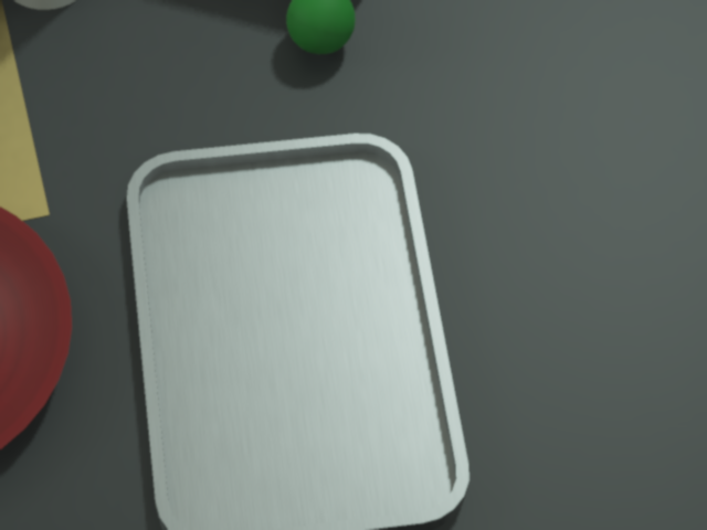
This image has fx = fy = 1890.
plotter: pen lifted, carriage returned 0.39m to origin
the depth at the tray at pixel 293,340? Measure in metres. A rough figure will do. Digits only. 1.07
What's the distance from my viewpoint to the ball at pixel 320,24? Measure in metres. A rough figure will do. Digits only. 1.15
